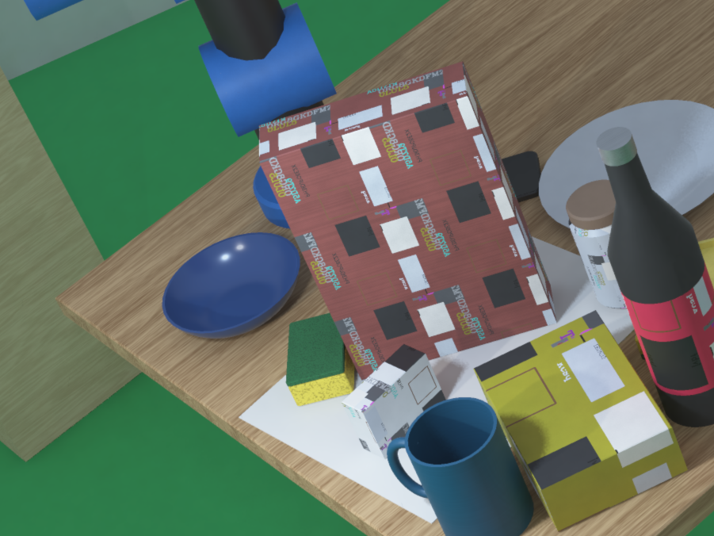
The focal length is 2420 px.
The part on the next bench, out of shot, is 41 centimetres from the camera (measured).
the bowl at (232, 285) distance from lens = 253 centimetres.
